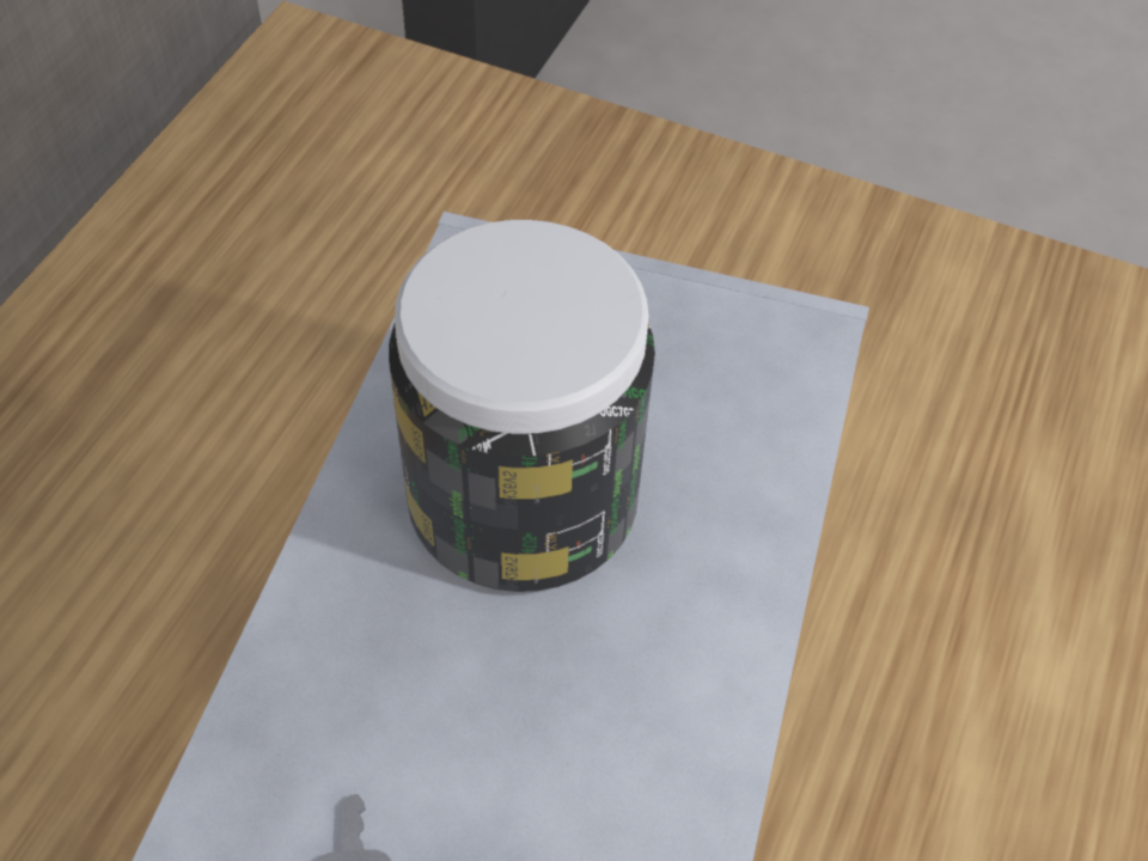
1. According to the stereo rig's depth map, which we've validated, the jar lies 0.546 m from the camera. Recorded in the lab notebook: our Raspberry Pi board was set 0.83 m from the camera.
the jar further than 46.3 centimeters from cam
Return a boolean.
true
